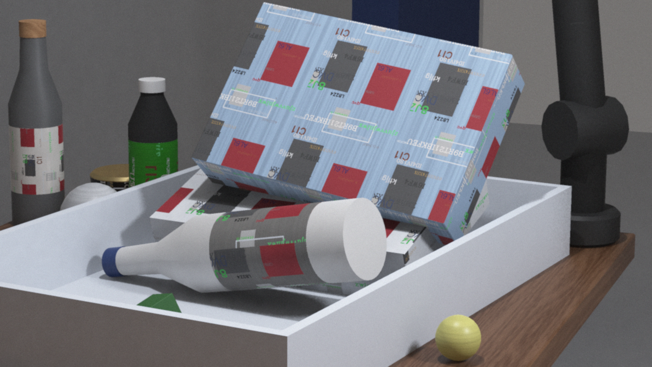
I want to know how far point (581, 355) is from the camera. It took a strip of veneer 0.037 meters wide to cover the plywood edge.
approx. 3.8 meters
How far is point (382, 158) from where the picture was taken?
approx. 1.72 meters
